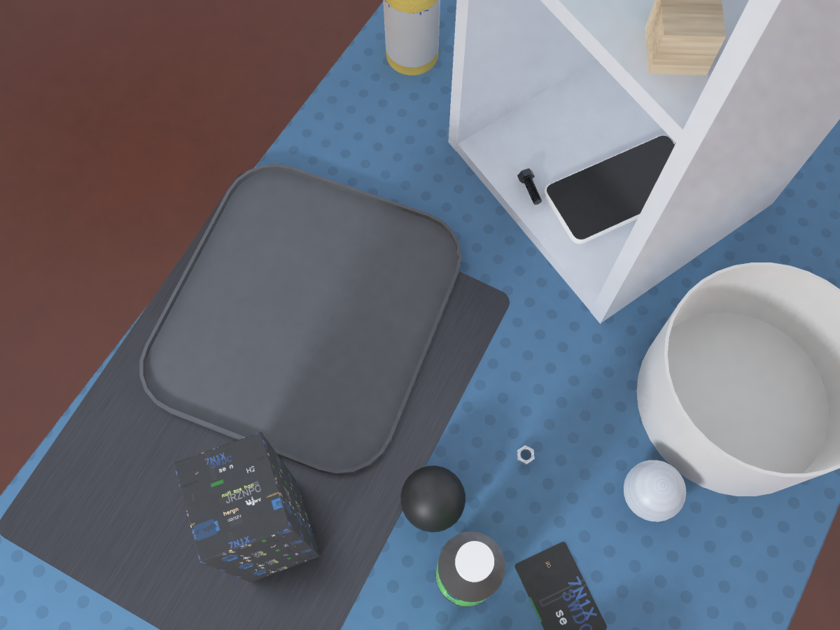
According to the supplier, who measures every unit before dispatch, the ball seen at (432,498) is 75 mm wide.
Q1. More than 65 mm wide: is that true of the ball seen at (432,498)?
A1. yes

